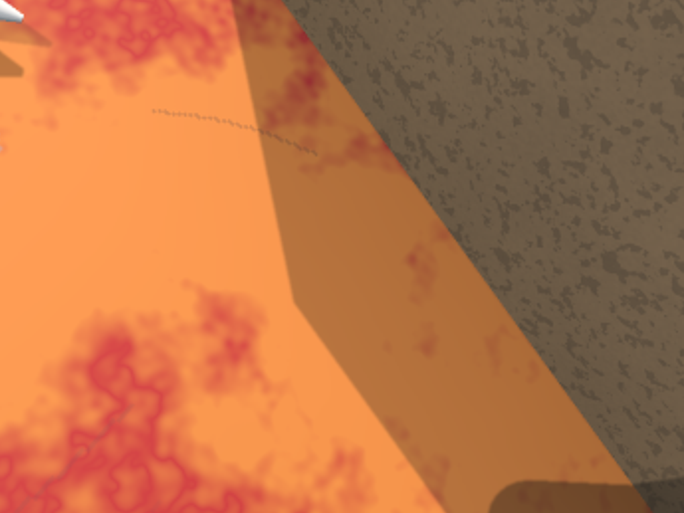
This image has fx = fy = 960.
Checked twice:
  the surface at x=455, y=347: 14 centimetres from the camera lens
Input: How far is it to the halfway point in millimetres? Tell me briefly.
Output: It works out to 70 millimetres.
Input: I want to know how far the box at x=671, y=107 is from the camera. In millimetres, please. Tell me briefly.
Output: Depth: 103 millimetres.
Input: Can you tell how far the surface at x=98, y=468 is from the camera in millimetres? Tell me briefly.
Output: It's 115 millimetres away.
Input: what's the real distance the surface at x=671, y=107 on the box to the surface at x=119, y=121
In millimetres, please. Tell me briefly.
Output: It comes to 70 millimetres.
